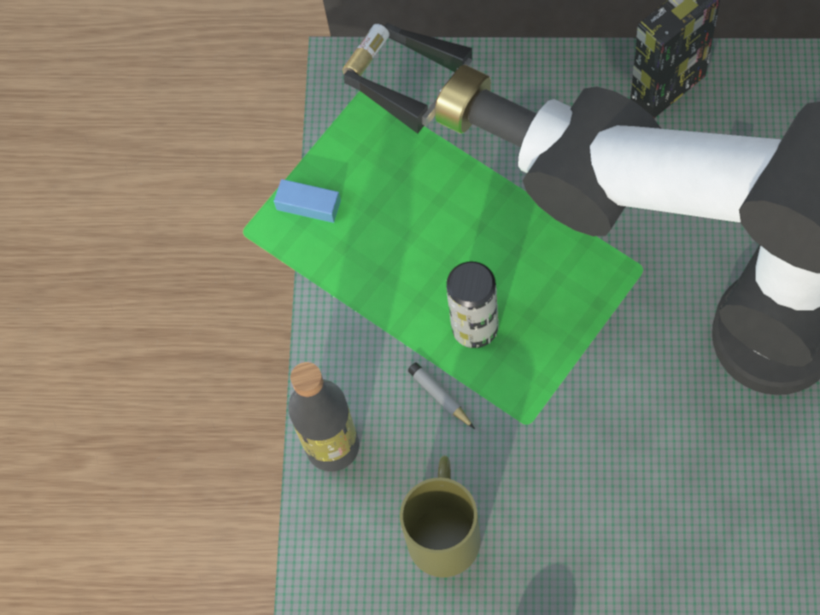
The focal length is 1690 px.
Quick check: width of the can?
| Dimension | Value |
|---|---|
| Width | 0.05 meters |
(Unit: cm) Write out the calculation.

Actual span ≈ 5.0 cm (from the question)
There's nothing to calculate: the width is 5.0 cm.
